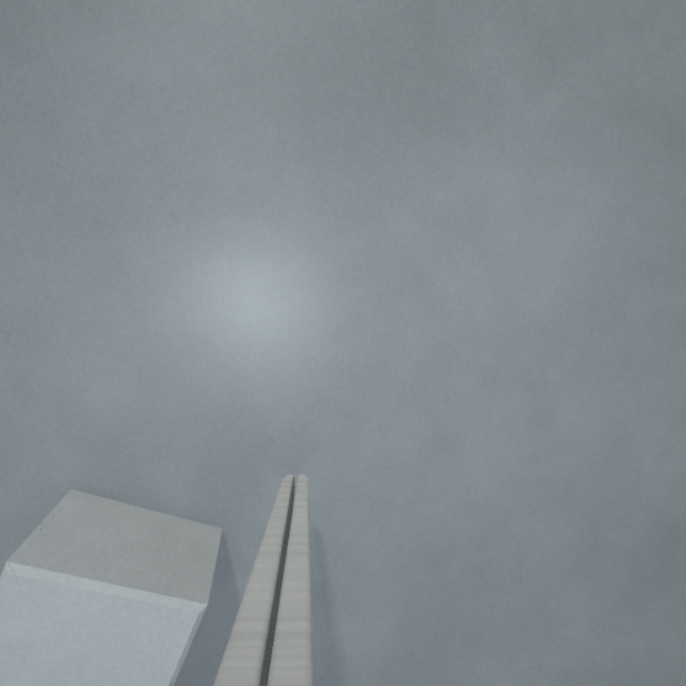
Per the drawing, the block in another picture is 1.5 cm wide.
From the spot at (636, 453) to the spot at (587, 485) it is 1.9 cm.
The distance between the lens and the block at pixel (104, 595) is 7.9 cm.
